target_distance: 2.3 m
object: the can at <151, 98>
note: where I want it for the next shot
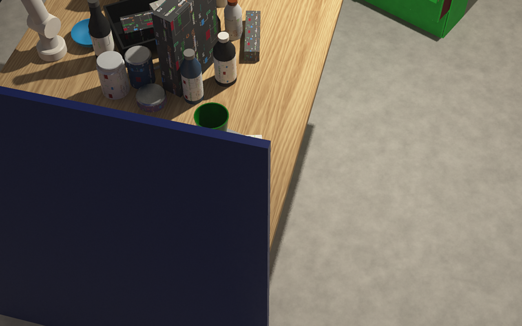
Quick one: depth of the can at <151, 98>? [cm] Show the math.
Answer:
Real size ≈ 8.3 cm
Edge pixels: (136, 100), (166, 95)
Size in pixels = √((166 − 136)² + (100 − 95)²) = 30 px
Focal length ≈ 760 px
Depth = focal length × real size / size in pixels = 760 × 8.3 / 30 = 210.3 cm
